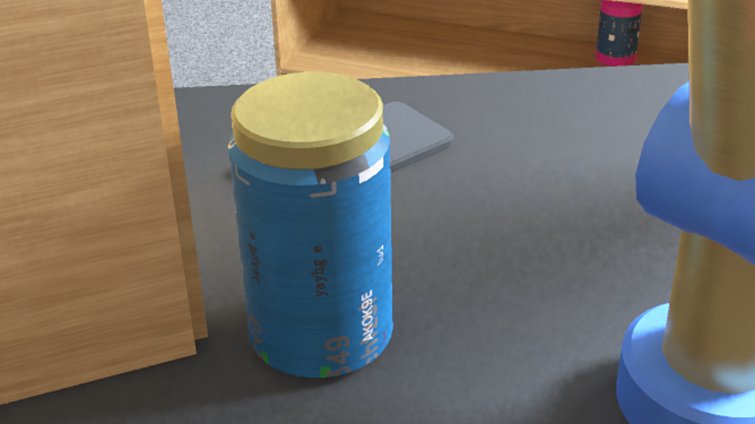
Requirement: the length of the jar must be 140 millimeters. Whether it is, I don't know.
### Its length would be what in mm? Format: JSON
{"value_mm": 157}

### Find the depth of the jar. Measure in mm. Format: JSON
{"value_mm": 470}

